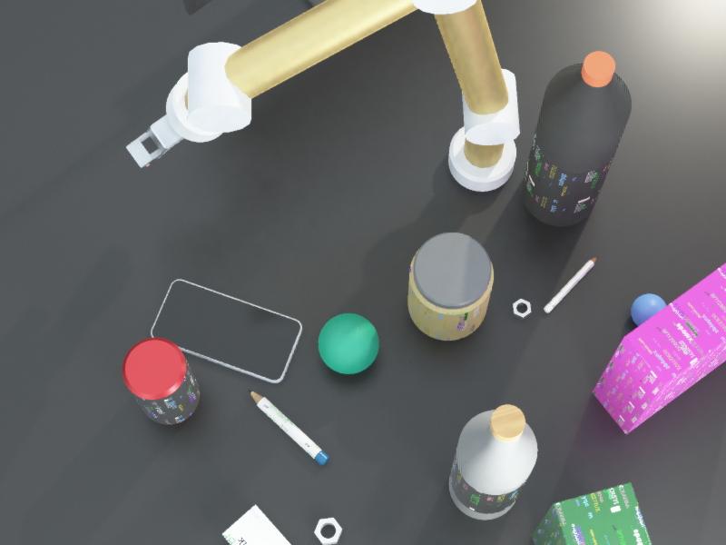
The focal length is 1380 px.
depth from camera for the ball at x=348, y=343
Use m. approx. 1.48m
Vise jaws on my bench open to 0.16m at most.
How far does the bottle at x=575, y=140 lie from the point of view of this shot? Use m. approx. 1.38m
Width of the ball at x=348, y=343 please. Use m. approx. 0.06m
